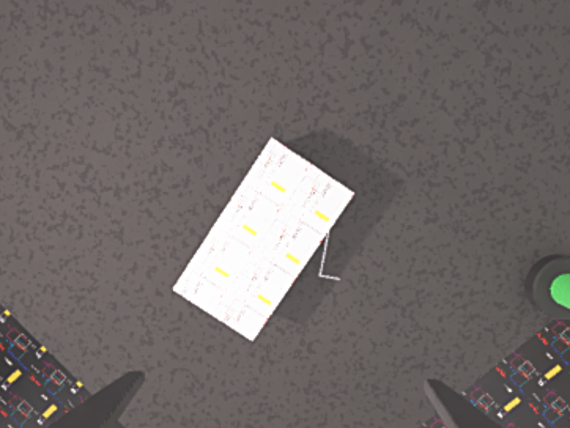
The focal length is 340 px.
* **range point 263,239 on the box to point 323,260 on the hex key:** 12.6 centimetres
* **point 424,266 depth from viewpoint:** 48.7 centimetres
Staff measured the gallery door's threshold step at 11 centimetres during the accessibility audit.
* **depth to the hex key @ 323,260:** 48.9 centimetres
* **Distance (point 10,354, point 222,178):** 162.9 centimetres
